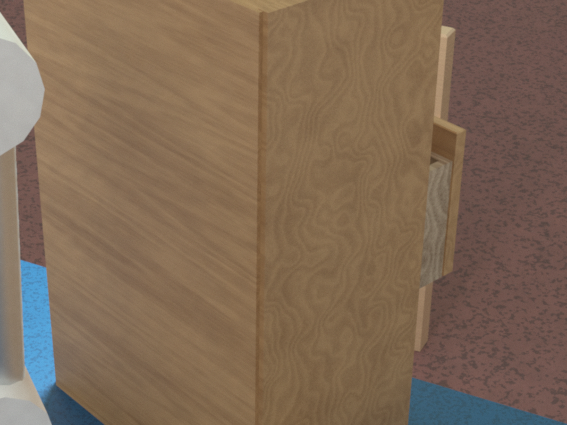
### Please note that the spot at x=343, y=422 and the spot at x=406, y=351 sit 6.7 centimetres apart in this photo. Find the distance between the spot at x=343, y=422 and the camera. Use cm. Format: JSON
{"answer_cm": 88.6}

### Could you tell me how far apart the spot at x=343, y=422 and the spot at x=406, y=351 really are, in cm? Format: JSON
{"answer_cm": 6.7}

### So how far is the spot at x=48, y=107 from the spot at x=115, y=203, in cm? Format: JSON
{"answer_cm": 8.6}

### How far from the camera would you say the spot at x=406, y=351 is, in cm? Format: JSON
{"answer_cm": 90.7}

